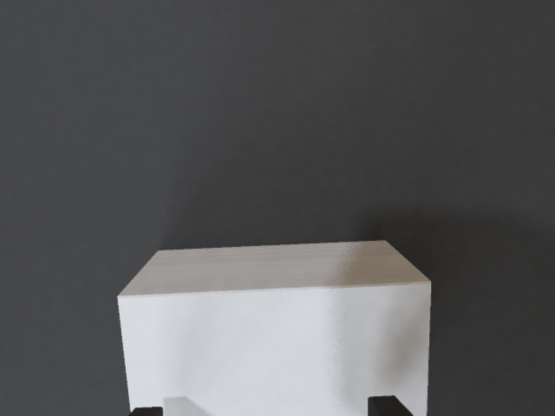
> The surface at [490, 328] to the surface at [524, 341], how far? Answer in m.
Around 0.011 m.
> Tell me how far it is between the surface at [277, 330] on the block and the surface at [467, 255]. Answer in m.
Around 0.062 m.
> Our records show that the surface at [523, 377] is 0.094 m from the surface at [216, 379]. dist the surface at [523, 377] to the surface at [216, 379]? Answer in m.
0.094 m.
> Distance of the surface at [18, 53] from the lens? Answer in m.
Around 0.1 m.
